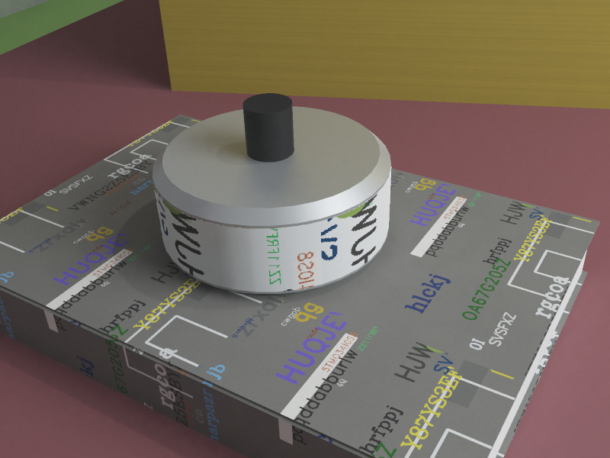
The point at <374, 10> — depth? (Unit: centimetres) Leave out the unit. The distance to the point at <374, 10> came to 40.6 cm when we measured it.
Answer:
40.6
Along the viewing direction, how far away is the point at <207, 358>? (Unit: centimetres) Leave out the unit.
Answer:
21.6
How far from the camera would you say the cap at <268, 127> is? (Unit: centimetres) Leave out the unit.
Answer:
23.7
